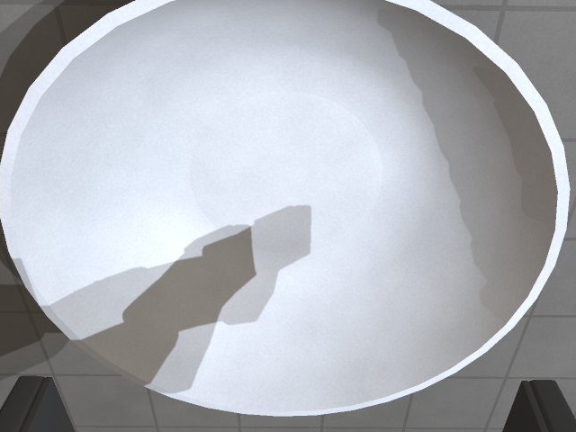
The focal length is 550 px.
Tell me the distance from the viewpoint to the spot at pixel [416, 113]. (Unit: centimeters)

16.7 centimetres.

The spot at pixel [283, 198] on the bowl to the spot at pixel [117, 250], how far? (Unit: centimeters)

5.9 centimetres.

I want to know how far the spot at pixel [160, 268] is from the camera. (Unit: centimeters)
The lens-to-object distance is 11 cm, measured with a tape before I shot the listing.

11 centimetres.

